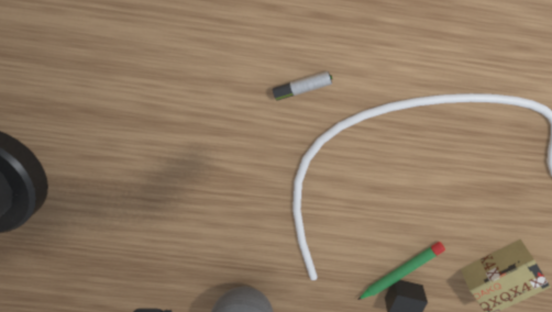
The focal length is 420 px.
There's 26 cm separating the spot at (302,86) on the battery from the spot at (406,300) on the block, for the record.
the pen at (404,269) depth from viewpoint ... 45.5 cm
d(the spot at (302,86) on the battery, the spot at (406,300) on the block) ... 26 cm
